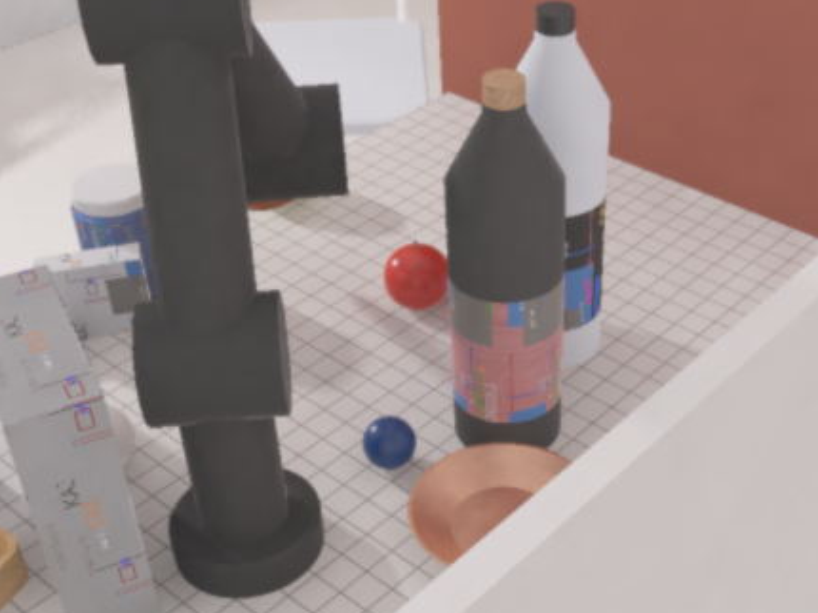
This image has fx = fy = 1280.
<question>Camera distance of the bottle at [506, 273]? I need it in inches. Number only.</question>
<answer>36.1</answer>
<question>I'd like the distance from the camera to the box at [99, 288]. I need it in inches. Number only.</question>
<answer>44.4</answer>
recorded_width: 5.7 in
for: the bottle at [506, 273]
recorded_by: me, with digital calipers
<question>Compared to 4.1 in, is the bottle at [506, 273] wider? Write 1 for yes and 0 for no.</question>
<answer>1</answer>
